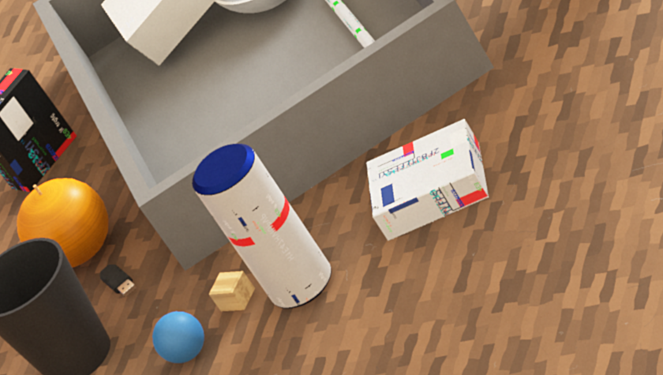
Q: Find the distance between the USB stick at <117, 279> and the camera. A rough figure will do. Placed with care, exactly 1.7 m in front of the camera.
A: 1.7 m.
